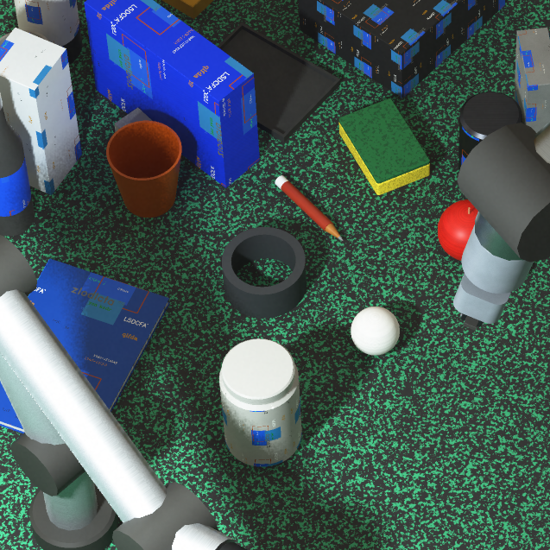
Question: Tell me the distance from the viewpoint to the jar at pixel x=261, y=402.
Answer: Approximately 3.37 m

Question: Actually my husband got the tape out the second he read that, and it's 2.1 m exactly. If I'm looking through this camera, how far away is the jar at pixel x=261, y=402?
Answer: 2.1 m

